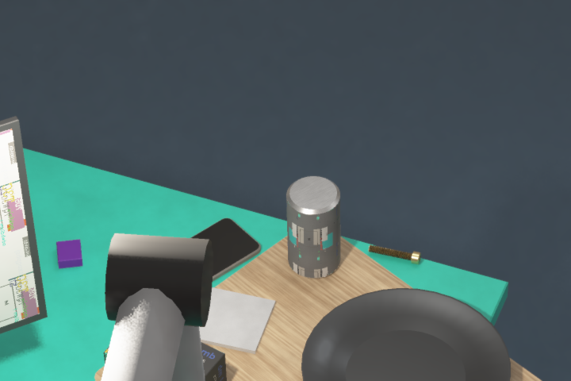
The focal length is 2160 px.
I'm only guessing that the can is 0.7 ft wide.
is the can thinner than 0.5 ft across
yes
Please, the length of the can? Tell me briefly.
Maybe 0.4 ft.
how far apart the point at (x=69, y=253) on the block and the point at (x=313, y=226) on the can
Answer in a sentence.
It comes to 1.1 ft.
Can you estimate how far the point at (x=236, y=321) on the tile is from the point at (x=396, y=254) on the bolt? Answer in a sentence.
It comes to 0.7 ft.
